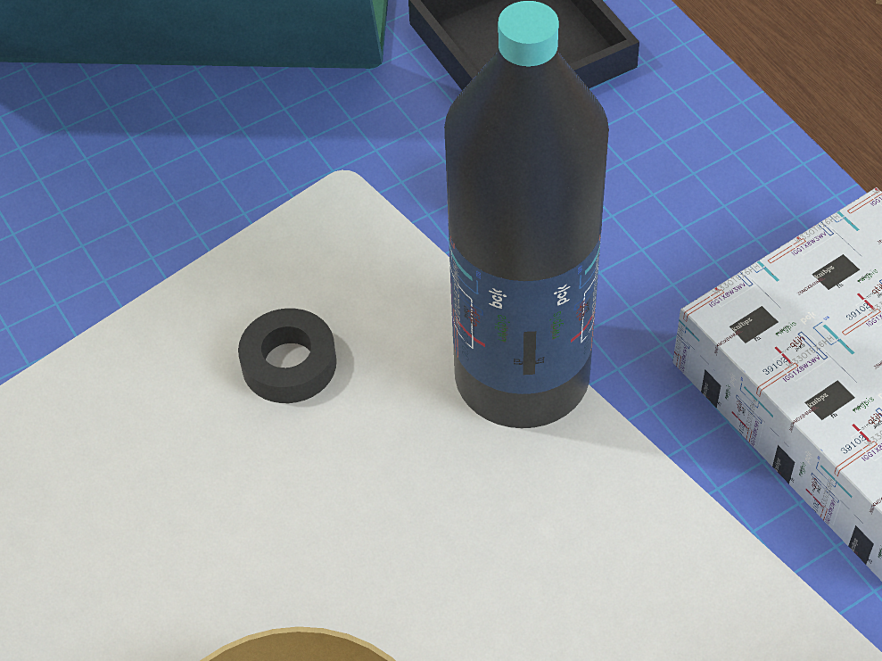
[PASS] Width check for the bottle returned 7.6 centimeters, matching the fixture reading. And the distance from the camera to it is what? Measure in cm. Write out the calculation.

Real size = 7.6 cm (given)
Opposite edges: (448, 214), (602, 214)
Apparent size = 602 - 448 = 154 px
Focal length ≈ 1680 px
Distance = focal length * real size / apparent size = 1680 * 7.6 / 154 = 82.9 cm
